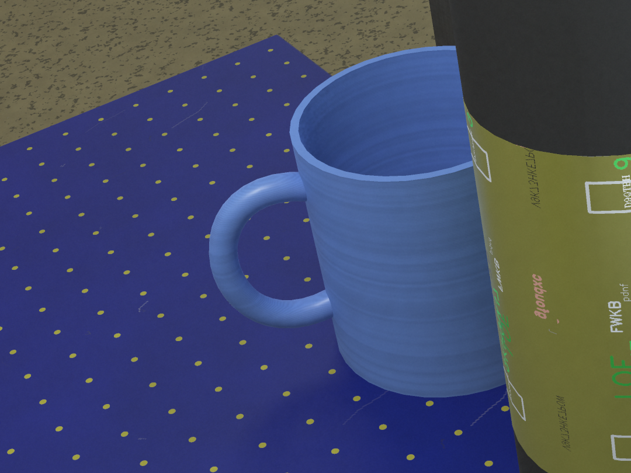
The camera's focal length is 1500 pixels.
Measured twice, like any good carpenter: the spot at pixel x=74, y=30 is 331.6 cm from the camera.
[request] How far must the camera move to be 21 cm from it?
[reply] 310.6 cm
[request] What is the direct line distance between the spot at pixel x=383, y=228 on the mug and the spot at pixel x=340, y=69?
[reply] 235 cm
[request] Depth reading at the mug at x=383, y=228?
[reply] 61.1 cm
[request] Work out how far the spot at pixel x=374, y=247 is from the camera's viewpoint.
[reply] 61.9 cm
